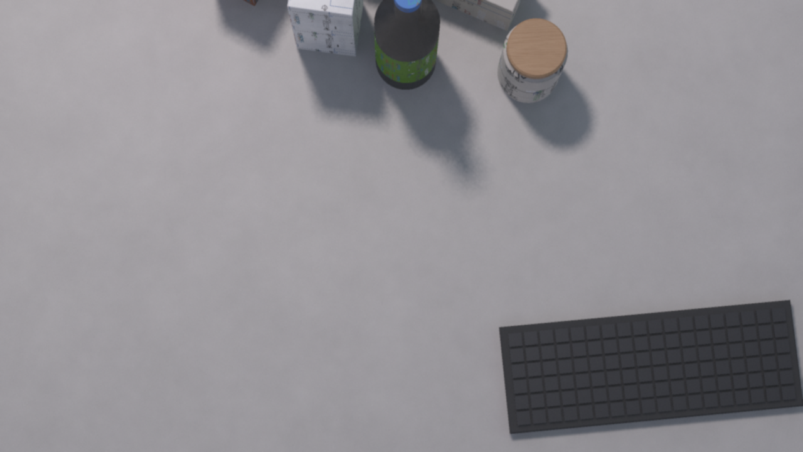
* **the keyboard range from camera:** 2.06 m
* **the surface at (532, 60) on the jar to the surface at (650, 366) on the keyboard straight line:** 0.4 m
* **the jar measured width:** 0.08 m
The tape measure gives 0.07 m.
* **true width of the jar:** 0.07 m
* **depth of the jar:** 1.85 m
